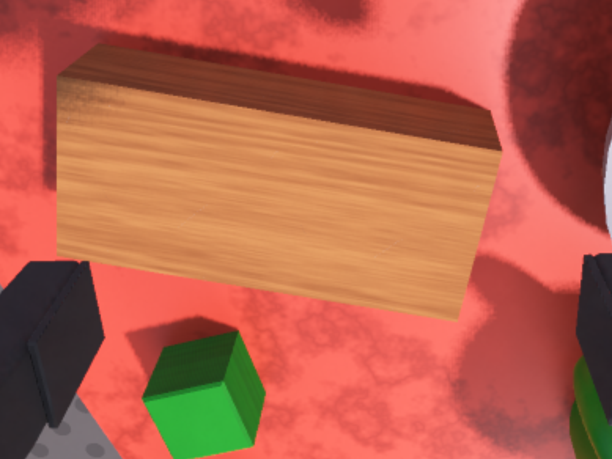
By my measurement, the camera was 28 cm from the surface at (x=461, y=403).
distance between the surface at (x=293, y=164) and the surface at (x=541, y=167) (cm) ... 8
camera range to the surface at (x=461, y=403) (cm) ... 28
